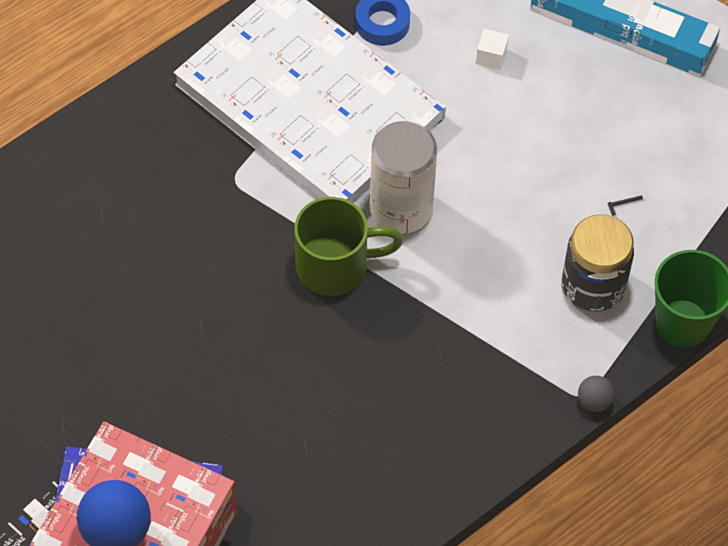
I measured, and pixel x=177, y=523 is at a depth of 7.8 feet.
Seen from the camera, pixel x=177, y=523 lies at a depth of 7.8 feet.
